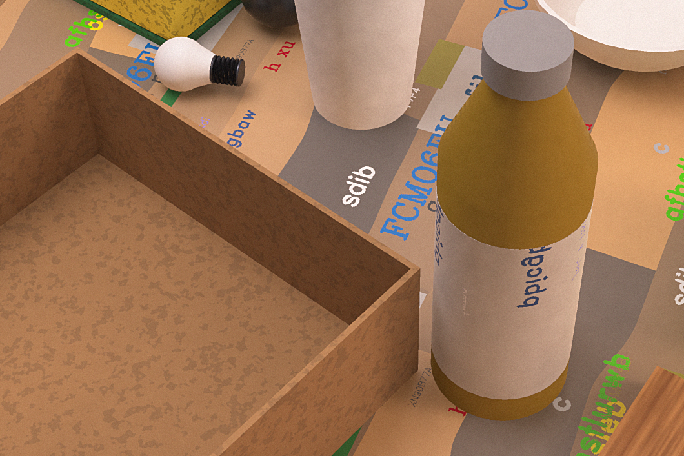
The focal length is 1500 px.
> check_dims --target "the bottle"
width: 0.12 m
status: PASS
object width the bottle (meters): 0.12
